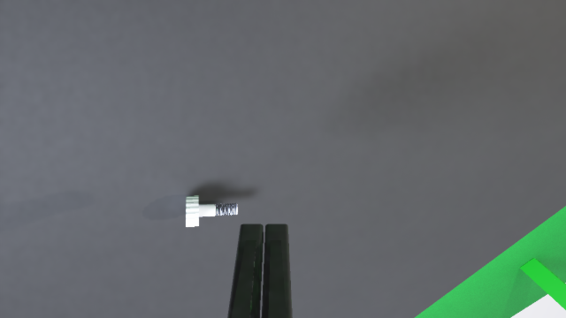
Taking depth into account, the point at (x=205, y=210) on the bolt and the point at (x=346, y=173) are 104 millimetres apart.
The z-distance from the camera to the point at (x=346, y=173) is 203 millimetres.
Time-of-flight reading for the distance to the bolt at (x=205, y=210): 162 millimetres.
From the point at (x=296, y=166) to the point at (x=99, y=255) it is 141 millimetres.
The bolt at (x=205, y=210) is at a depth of 162 millimetres.
